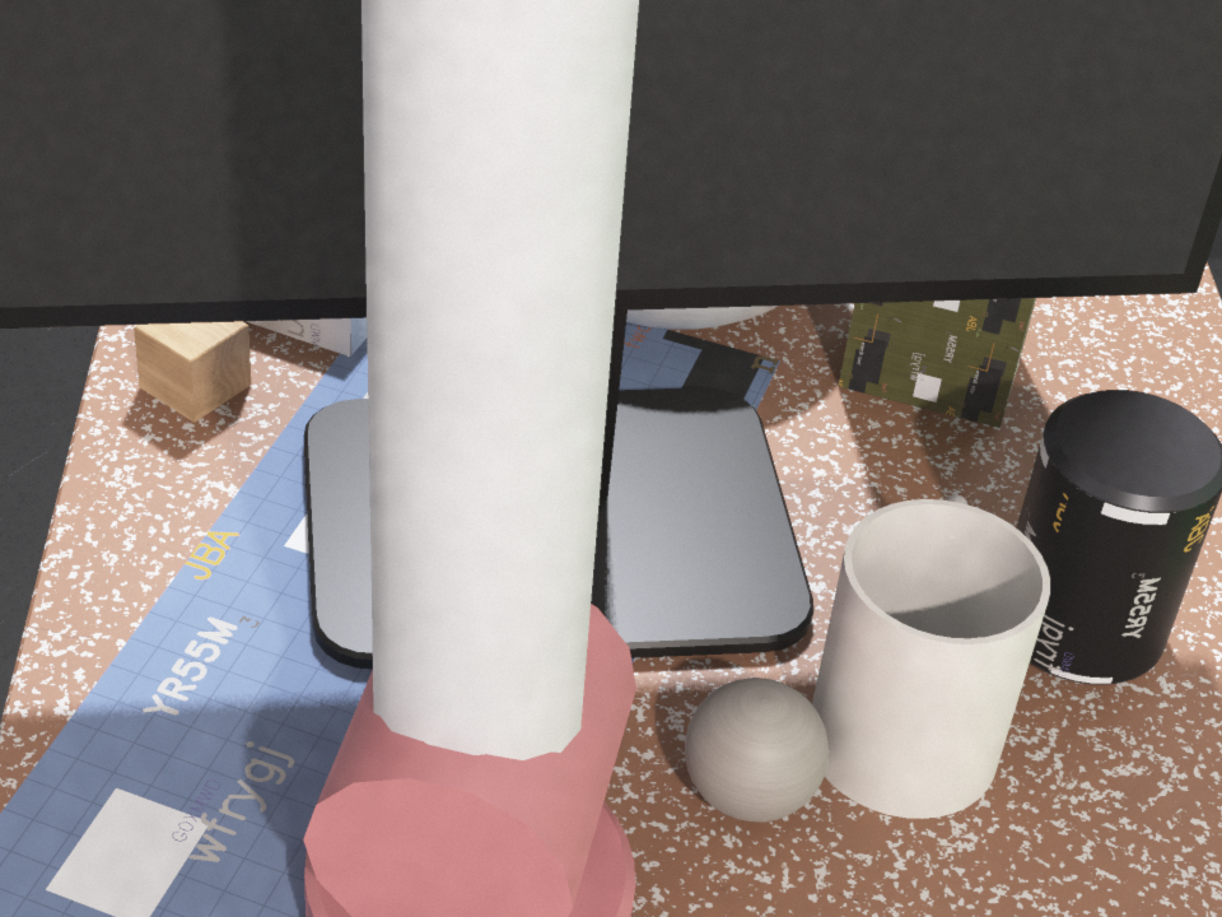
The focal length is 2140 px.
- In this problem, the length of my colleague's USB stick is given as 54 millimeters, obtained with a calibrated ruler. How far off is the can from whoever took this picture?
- 857 millimeters
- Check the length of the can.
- 126 millimeters
